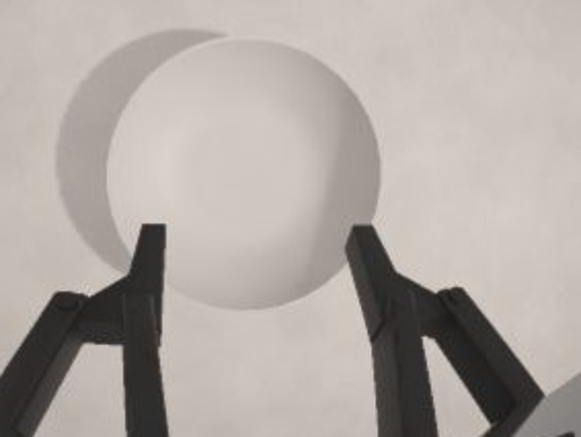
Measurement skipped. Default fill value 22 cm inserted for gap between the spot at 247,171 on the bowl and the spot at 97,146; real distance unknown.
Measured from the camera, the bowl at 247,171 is 34.7 cm away.
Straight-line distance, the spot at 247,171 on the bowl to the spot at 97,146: 10.7 cm.
